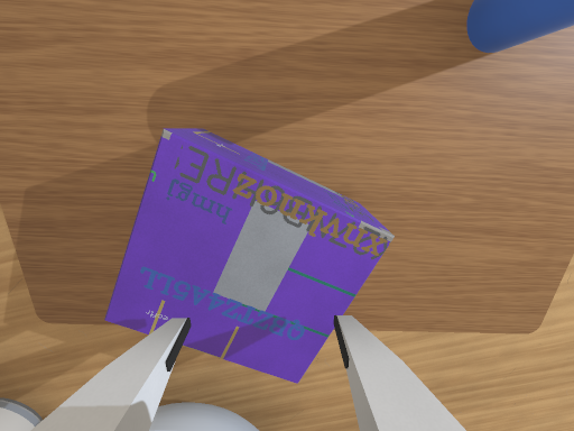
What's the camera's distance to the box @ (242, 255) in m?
0.108 meters.
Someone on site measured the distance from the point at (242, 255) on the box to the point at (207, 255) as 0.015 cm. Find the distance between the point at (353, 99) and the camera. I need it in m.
0.138 meters.
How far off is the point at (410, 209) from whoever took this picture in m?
0.159 meters.
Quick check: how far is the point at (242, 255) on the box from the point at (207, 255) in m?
That 0.015 cm doesn't fit this picture. I'd estimate 0.015 meters.
